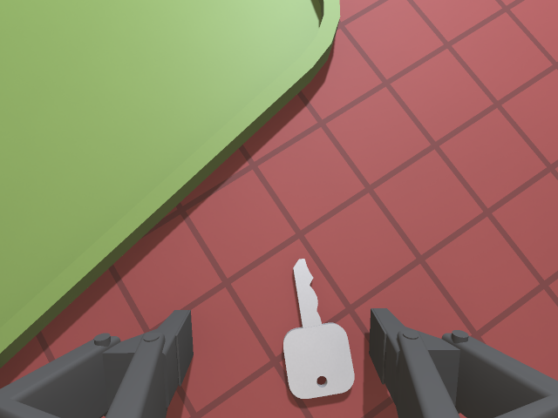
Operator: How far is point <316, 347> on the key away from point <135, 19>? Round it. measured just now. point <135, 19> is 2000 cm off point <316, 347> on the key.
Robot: Roughly 16 cm. The 2000 cm figure must have the wrong number or unit.
